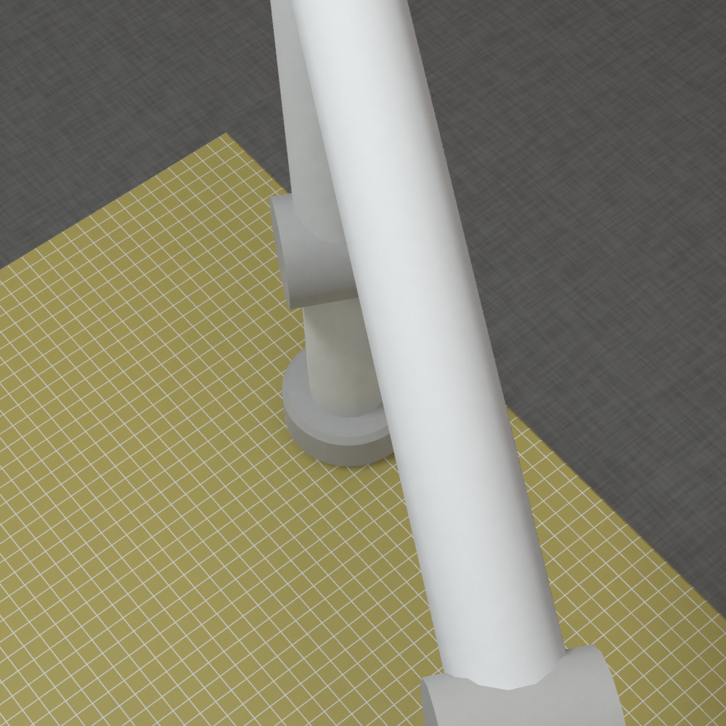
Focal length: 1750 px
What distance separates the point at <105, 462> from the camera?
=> 118.3 centimetres
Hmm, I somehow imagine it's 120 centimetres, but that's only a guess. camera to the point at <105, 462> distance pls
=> 118.3 centimetres
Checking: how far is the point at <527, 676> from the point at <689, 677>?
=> 39.8 centimetres
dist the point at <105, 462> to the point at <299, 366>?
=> 14.6 centimetres
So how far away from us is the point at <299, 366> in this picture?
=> 118 centimetres
